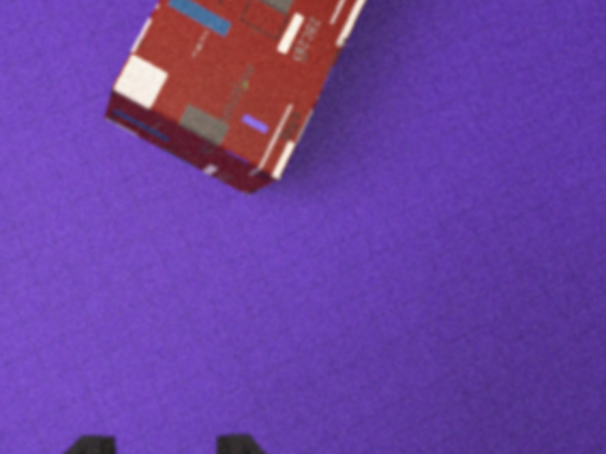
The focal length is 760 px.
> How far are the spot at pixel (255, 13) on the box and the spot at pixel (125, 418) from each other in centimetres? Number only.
14.4
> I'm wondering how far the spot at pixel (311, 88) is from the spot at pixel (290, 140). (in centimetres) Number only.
1.9
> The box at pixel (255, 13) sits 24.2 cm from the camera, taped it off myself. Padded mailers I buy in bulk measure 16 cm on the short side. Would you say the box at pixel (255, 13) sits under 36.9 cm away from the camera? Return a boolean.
True
